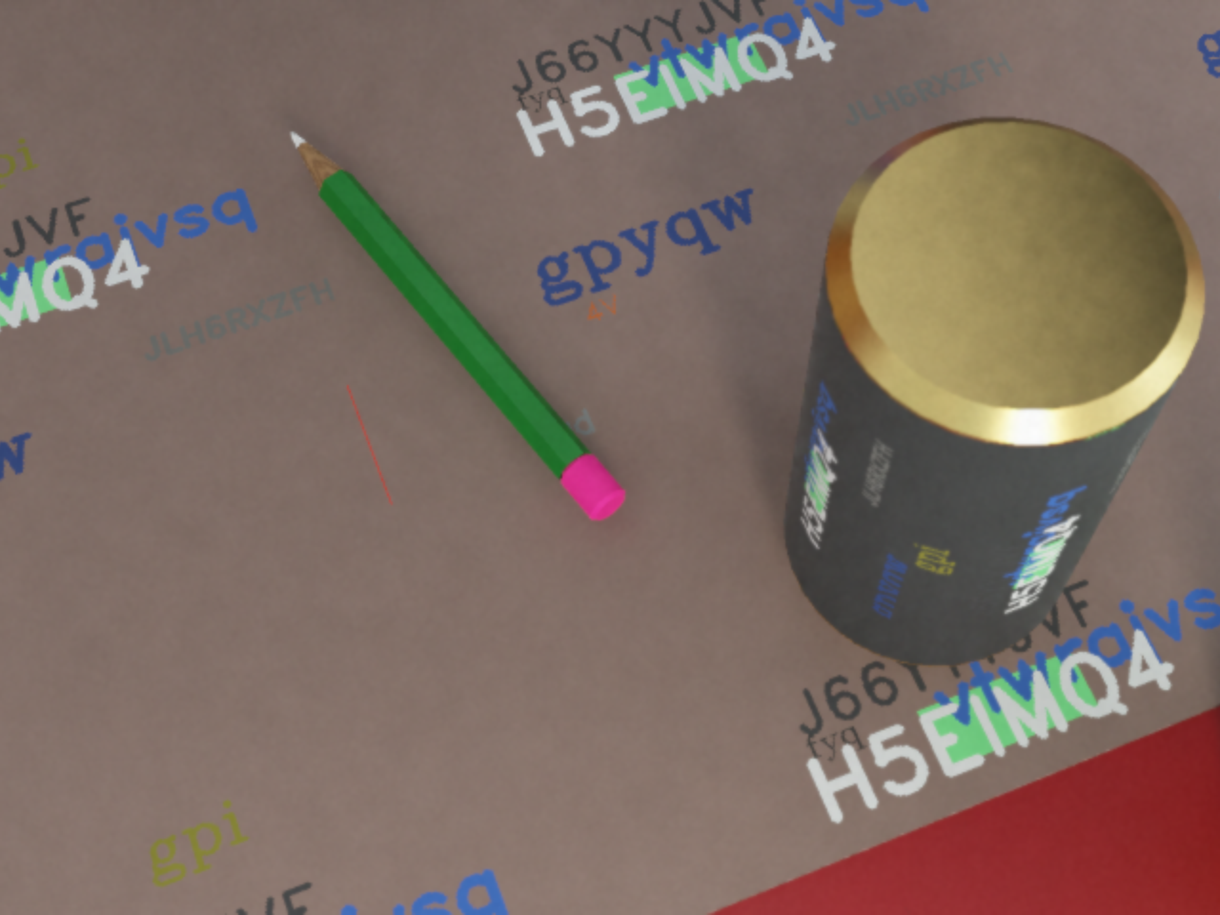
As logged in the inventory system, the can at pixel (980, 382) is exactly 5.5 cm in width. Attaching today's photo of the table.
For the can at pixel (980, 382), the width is 5.5 cm.
